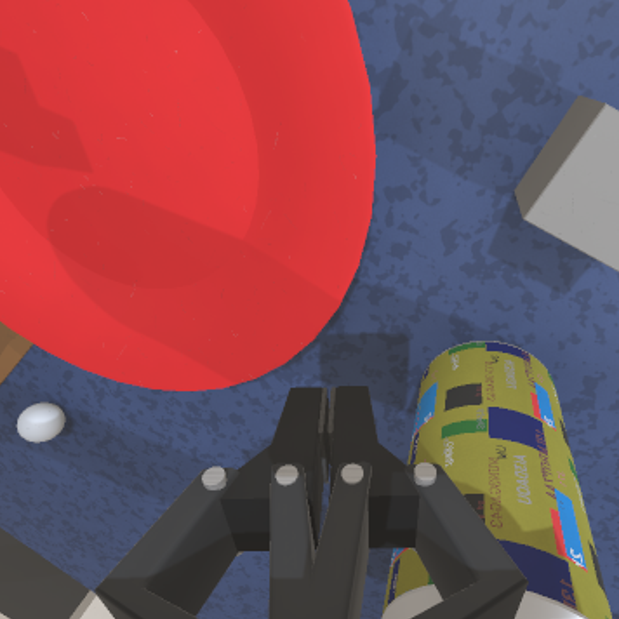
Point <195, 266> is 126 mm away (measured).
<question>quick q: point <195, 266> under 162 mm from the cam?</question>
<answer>yes</answer>
